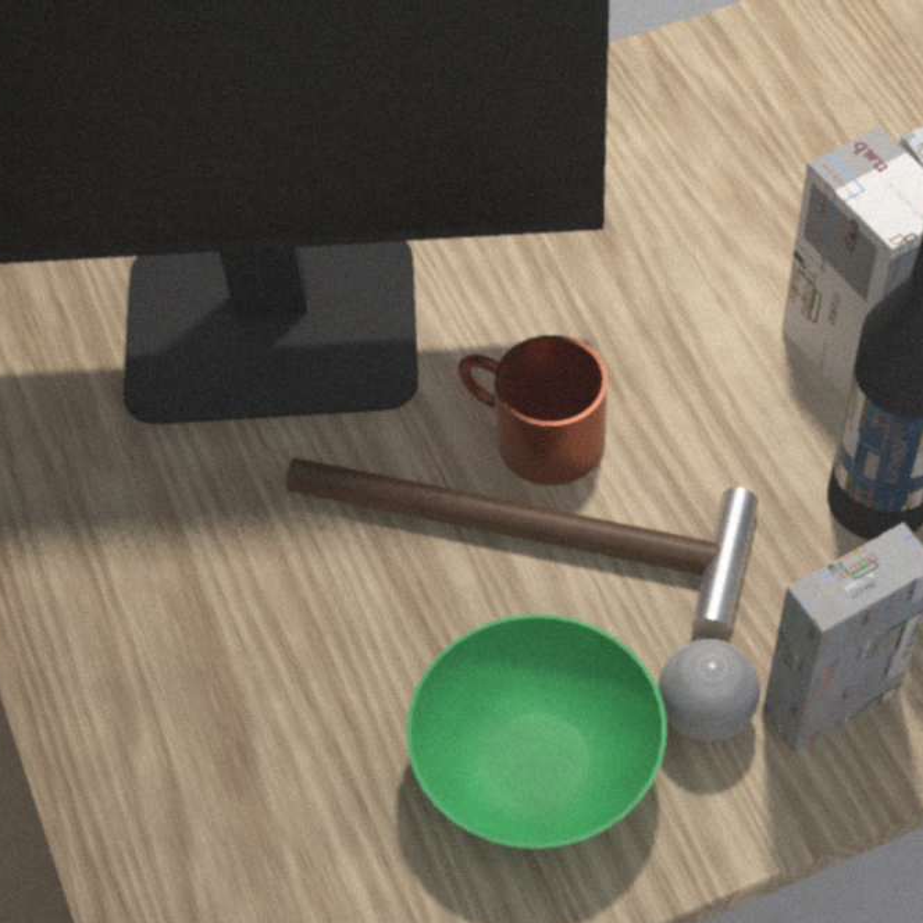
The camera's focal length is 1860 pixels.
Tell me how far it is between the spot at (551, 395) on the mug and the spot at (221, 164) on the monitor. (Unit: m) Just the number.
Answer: 0.292
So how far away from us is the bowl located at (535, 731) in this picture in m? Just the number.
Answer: 1.248
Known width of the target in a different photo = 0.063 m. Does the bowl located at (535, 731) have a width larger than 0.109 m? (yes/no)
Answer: yes
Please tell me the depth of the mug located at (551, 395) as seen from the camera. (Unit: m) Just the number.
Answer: 1.387
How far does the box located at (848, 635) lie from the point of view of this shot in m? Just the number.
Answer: 1.13
